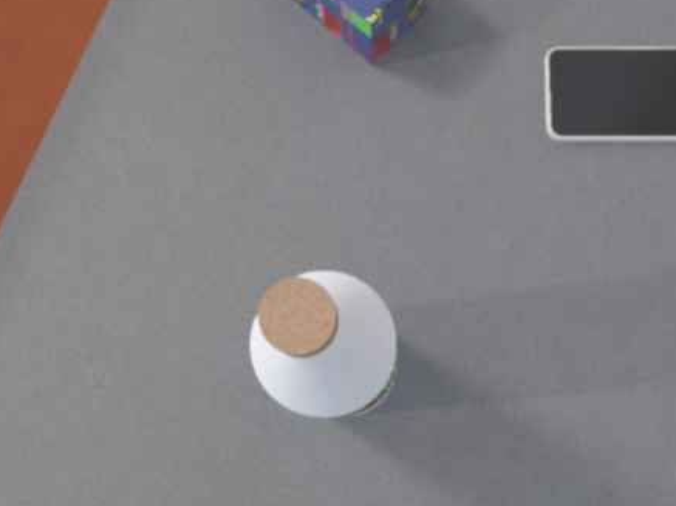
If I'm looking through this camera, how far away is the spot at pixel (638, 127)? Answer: Approximately 24.2 in.
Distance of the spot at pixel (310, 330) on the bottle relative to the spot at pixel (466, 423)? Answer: Roughly 12.4 in in a straight line.
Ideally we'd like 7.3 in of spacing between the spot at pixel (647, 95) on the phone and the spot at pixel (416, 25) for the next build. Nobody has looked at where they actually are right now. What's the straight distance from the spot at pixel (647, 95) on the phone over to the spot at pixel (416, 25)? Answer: Somewhere around 7.5 in.
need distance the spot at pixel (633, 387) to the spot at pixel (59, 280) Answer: They're about 17.4 in apart.
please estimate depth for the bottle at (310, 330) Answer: Maybe 12.1 in.
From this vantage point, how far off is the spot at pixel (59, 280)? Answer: 24.9 in, roughly.
